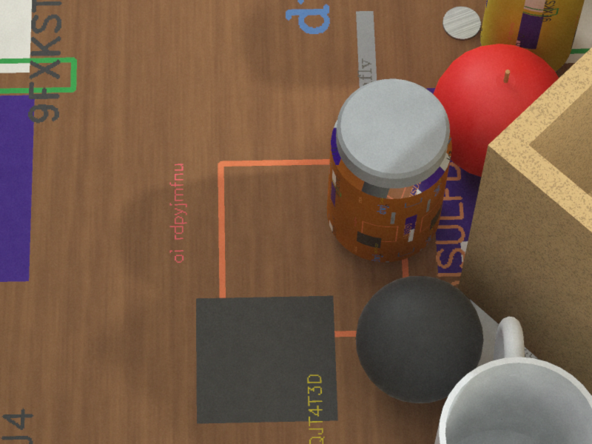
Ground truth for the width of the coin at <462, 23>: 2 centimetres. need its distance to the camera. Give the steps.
Physical size ≈ 2.0 cm (as stated)
Opposite edges: (442, 23), (480, 23)
Apparent size = 480 - 442 = 38 px
Focal length ≈ 2050 px
Depth = focal length * physical size / apparent size = 2050 * 2.0 / 38 = 107.9 cm
